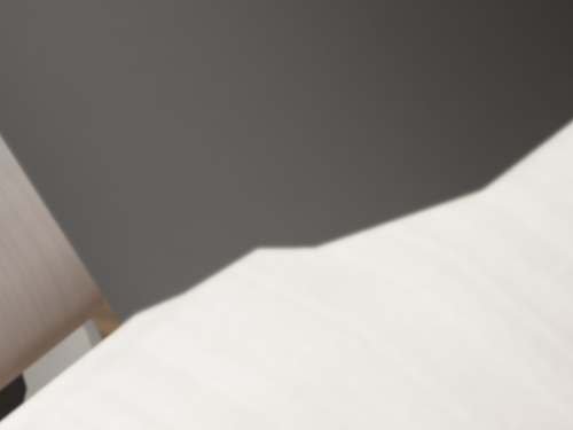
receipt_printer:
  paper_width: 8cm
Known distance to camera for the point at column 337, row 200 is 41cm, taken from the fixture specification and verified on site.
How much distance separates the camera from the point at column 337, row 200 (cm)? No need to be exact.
41
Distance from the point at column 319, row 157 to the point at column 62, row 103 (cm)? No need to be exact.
4
